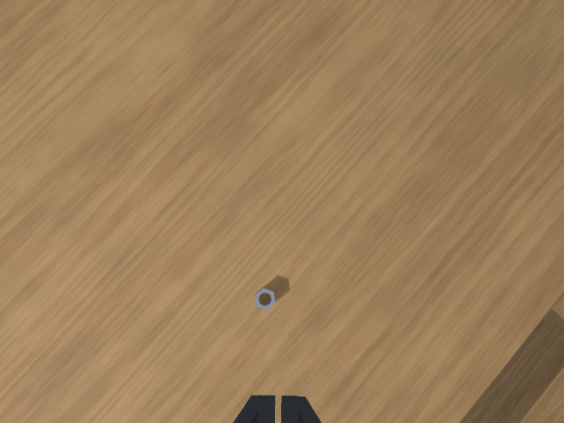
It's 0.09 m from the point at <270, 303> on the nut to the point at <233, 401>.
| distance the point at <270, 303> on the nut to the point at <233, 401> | 0.09 m |
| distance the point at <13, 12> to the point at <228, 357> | 0.368 m |
